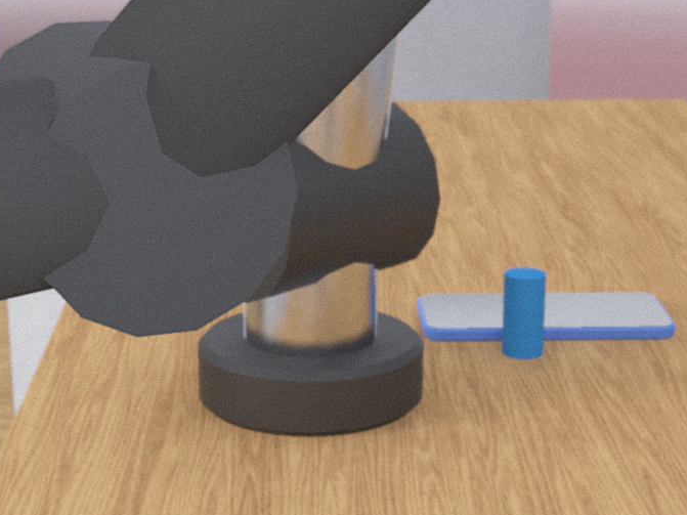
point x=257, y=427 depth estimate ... 84.5 centimeters
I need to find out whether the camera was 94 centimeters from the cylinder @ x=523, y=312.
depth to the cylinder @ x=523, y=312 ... 95 centimeters
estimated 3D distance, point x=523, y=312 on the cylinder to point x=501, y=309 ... 7.1 centimeters
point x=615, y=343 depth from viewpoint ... 98.5 centimeters
